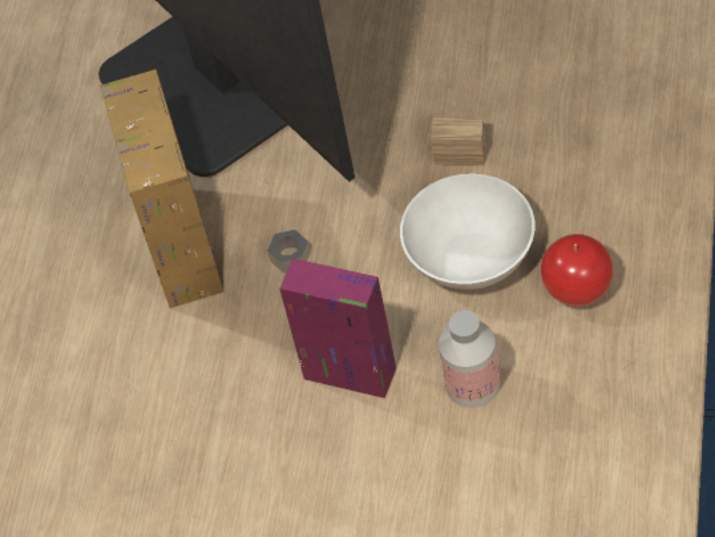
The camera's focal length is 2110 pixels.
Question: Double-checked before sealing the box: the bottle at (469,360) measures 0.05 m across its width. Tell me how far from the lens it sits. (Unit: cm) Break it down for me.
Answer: Actual span ≈ 5.0 cm (your figure)
Edges: (441, 363), (496, 355)
Apparent span = √((496 - 441)² + (363 - 355)²) = 56 px
Depth = focal length × actual span / apparent span = 2110 × 5.0 / 56 = 188.4 cm
